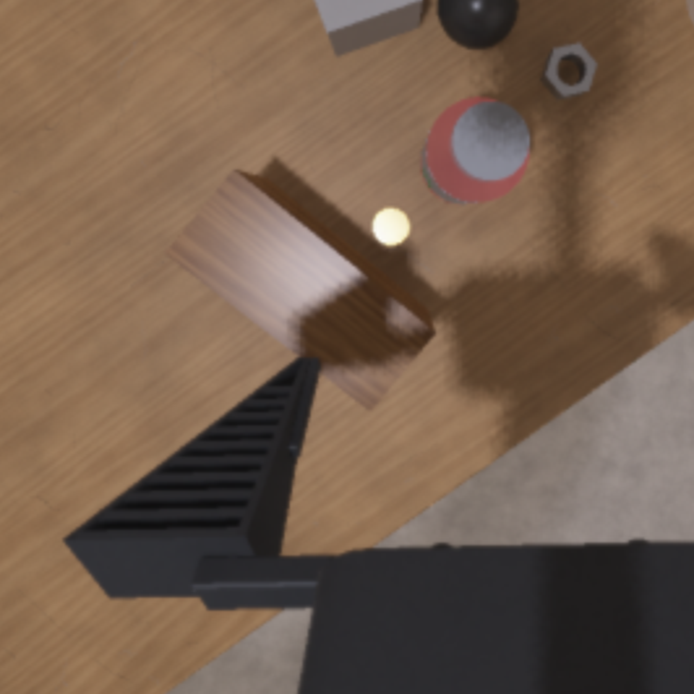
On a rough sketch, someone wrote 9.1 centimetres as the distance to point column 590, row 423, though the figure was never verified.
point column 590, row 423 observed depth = 128.8 centimetres
